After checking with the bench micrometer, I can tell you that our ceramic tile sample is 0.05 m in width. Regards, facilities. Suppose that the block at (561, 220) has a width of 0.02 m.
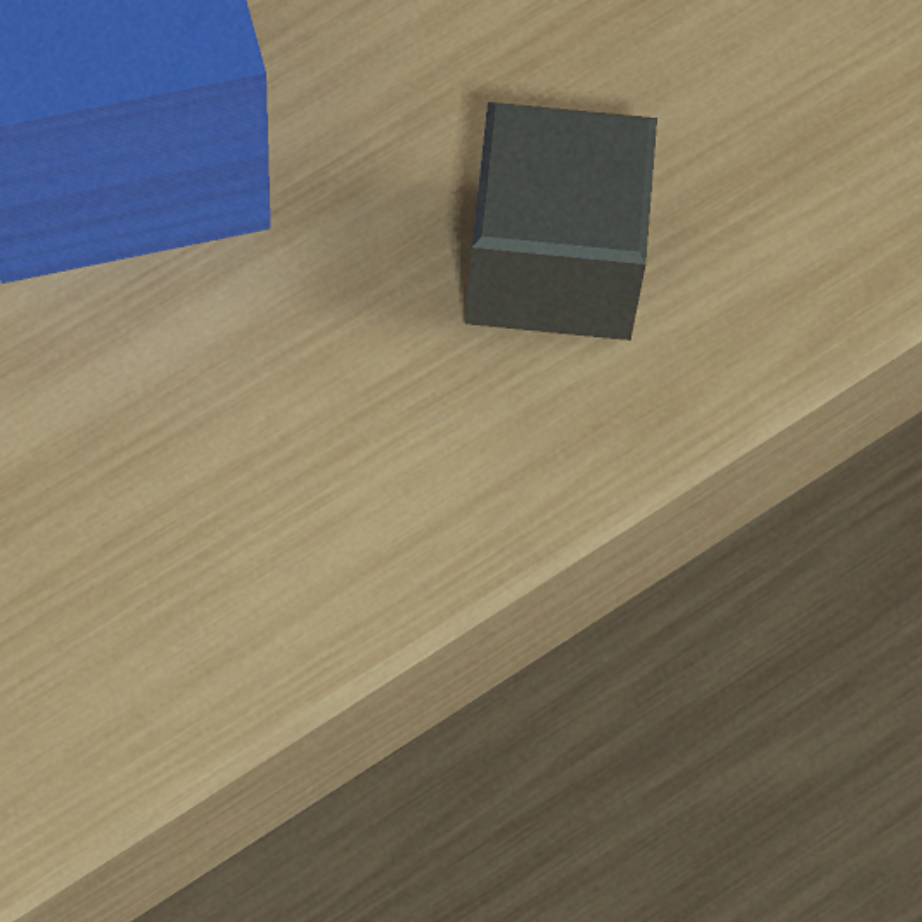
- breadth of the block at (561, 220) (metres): 0.02
